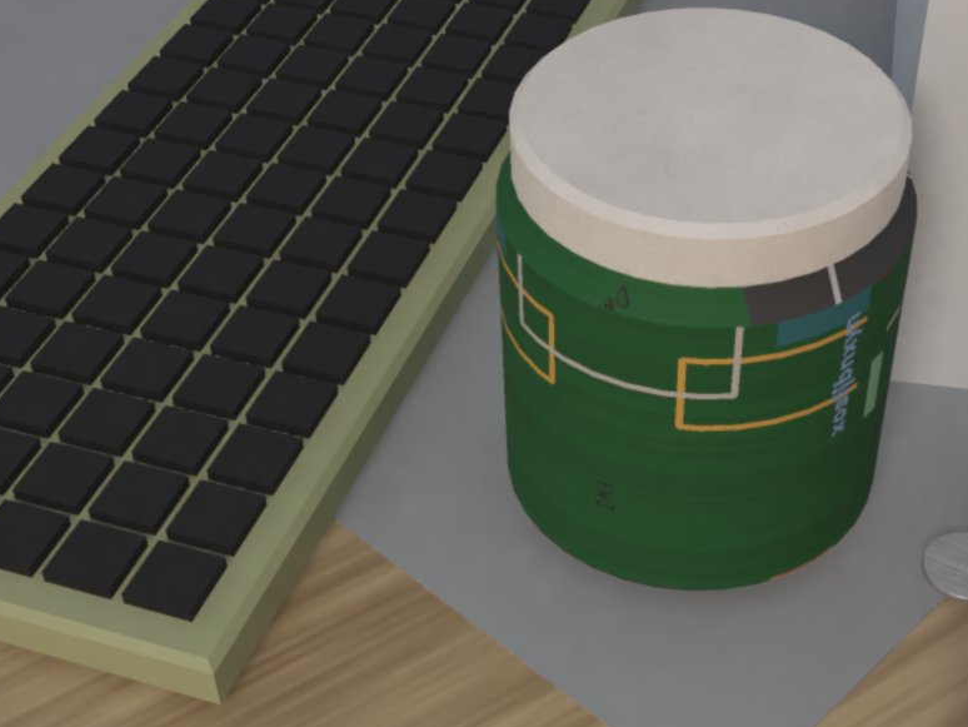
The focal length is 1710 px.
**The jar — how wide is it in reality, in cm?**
8.1 centimetres

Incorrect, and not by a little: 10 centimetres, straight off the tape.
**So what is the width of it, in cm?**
10 centimetres

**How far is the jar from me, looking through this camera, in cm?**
39.3 centimetres

